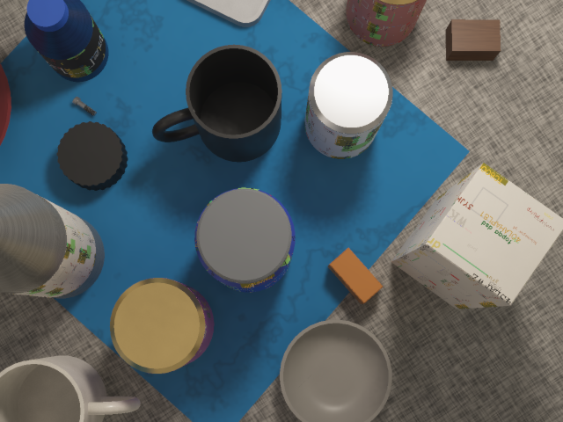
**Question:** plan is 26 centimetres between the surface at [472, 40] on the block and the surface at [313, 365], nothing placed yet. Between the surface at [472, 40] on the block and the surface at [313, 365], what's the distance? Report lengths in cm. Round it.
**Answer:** 32

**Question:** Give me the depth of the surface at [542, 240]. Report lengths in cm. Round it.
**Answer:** 64

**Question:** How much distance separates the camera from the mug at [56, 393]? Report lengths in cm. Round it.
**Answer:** 81

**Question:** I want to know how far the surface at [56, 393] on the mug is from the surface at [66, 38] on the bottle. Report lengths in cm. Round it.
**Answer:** 31

